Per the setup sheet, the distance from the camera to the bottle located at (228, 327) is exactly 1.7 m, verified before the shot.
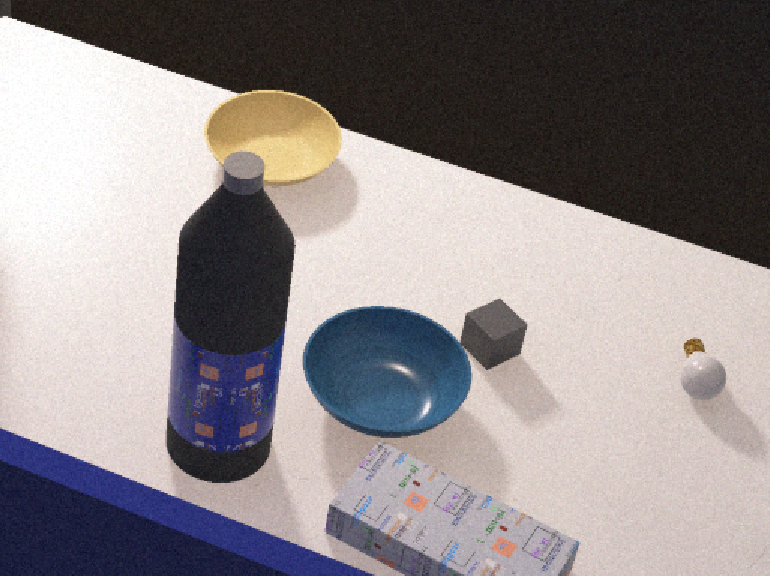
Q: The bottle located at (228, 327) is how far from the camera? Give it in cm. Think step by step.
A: Depth = 170.0 cm (given)
There's nothing to calculate: the depth is 170.0 cm.
